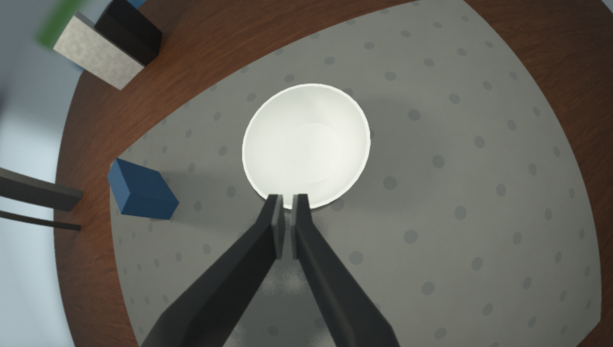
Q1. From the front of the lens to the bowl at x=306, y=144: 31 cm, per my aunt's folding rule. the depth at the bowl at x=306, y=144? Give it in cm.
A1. 31 cm

